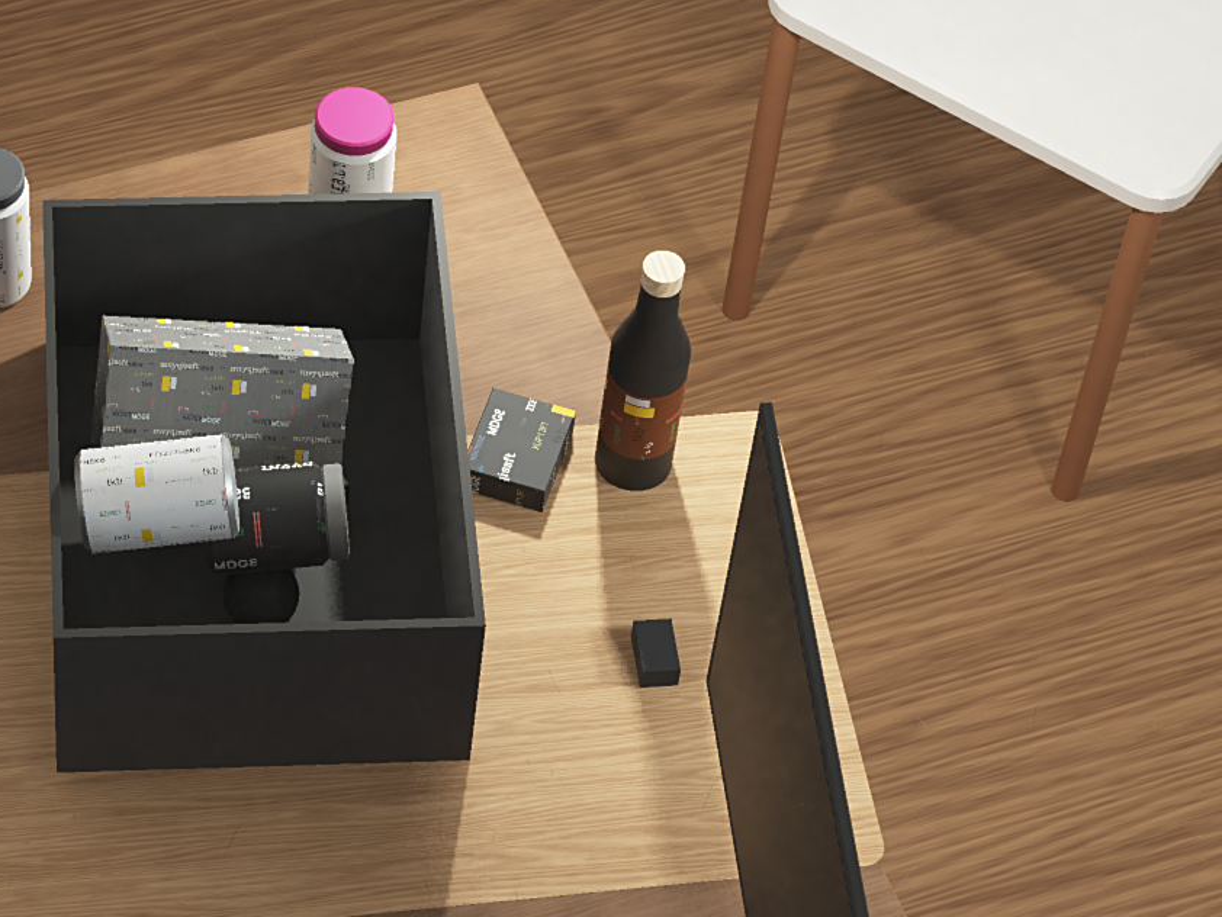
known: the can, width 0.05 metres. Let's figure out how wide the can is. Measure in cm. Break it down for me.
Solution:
True size = 5.0 cm, as given
So the width is 5.0 cm.
